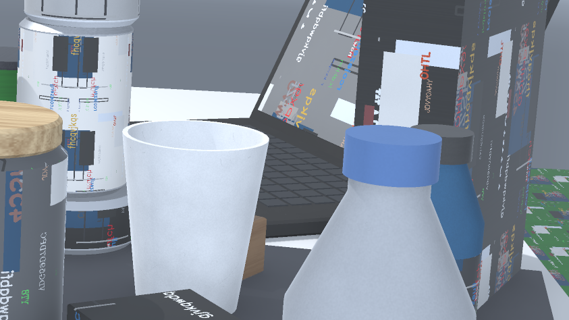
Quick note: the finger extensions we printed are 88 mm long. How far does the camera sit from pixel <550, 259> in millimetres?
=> 4231 mm
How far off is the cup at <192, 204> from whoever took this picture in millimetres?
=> 800 mm
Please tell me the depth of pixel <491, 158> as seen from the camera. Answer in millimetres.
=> 857 mm
